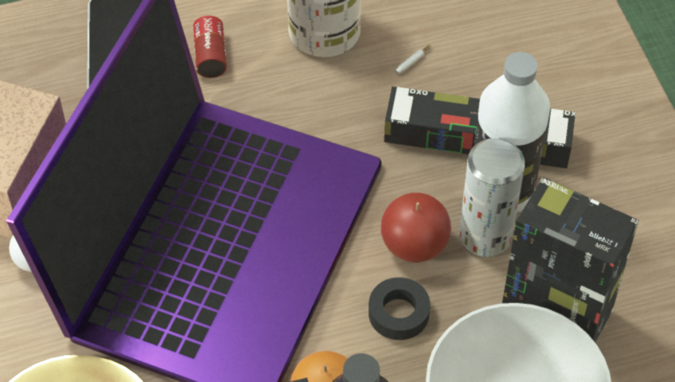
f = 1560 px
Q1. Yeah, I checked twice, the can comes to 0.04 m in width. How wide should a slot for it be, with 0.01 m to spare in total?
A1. 0.05 m.

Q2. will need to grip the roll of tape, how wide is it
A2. 0.05 m.

